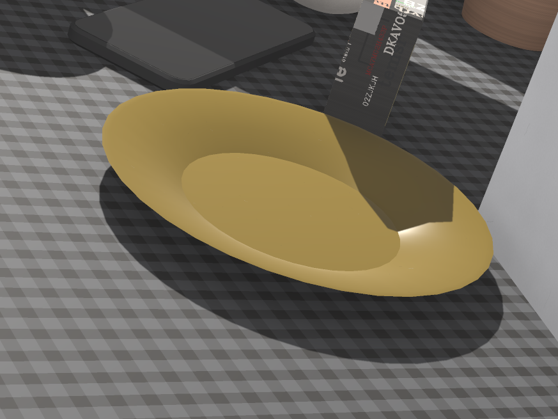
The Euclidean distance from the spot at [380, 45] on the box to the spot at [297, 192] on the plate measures 8.5 cm.
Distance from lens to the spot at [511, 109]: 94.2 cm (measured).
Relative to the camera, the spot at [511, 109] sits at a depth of 94.2 cm.
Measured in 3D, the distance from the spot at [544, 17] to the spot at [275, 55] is 20.8 cm.
